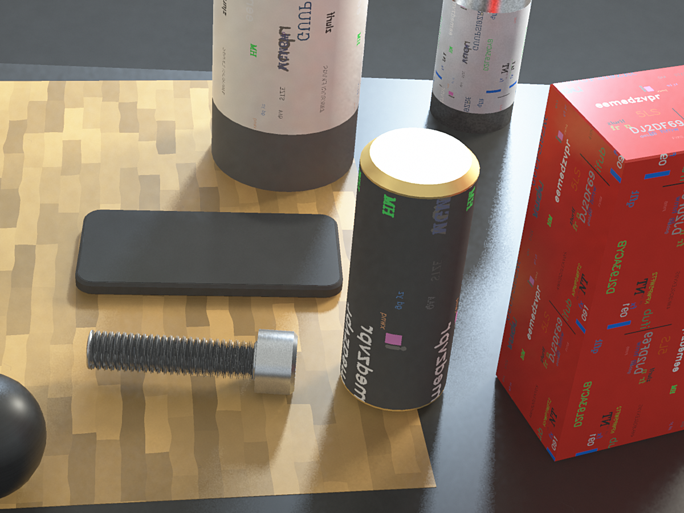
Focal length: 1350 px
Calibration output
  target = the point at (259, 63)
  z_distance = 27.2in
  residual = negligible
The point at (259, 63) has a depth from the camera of 27.2in.
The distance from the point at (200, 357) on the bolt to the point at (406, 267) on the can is 4.2in.
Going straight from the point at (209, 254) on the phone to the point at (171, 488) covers 5.9in.
